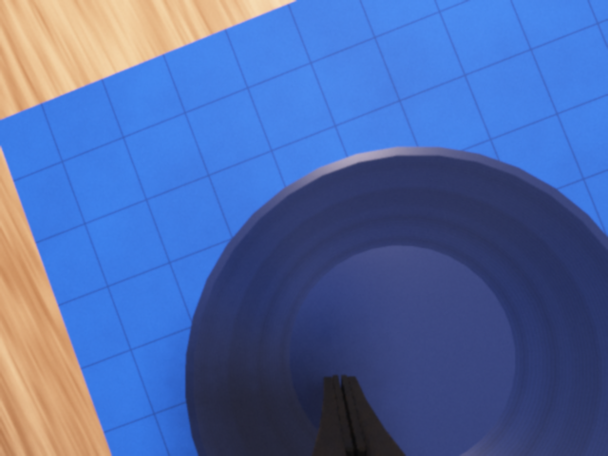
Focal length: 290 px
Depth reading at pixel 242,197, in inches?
5.1
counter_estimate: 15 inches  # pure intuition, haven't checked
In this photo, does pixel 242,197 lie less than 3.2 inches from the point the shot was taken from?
No.
